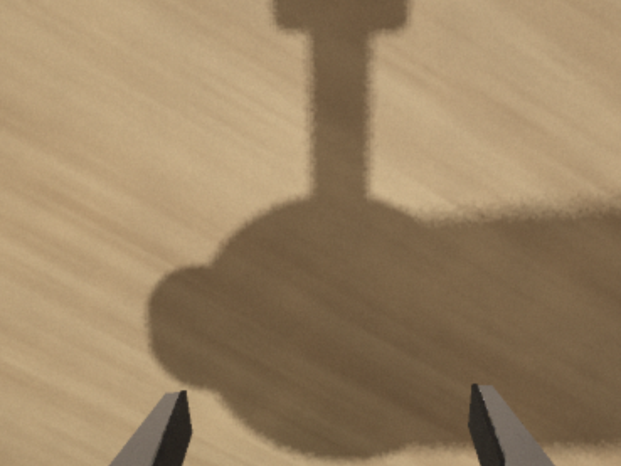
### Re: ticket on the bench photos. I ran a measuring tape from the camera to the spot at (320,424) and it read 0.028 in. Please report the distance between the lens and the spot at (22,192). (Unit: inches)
5.9 in

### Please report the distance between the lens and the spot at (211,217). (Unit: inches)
5.8 in

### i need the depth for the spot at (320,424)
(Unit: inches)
Roughly 6.5 in. The 0.028 in figure must have the wrong number or unit.

